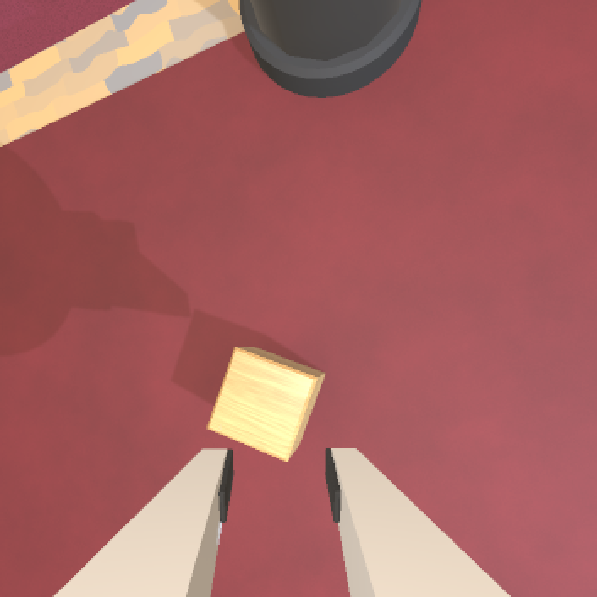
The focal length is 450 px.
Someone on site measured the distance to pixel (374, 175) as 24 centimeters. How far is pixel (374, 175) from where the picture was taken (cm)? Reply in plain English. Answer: 24 centimeters.
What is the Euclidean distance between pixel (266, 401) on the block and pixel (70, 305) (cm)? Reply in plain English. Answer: 14.3 centimeters
